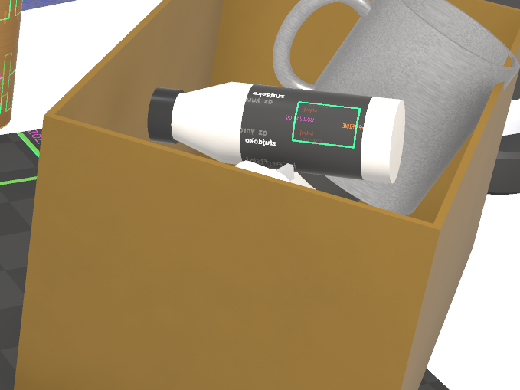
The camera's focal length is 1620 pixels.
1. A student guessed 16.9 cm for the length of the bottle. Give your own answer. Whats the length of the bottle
13.8 cm end to end.
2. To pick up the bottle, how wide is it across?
Approximately 4.4 cm.
